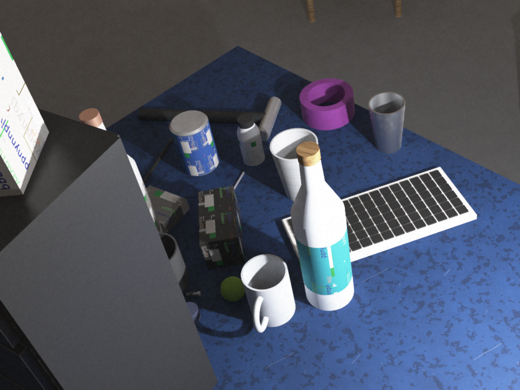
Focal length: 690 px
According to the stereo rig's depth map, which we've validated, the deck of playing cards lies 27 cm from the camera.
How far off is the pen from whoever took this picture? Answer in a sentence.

I'd say 139 cm.

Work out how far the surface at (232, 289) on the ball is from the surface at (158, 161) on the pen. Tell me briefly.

About 40 cm, straight-line.

